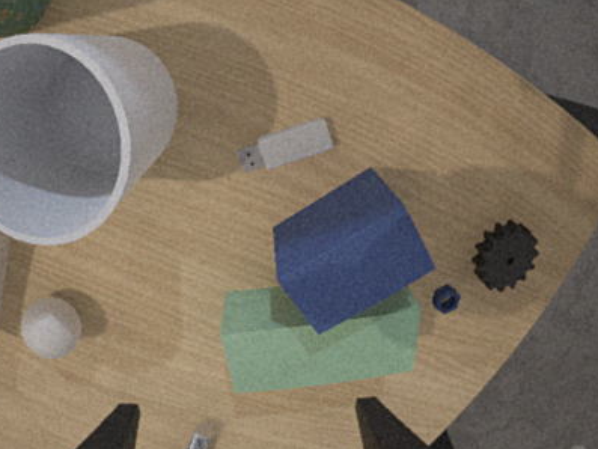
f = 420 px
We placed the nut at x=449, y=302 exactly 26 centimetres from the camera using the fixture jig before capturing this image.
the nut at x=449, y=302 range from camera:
26 centimetres
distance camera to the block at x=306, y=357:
21.9 centimetres
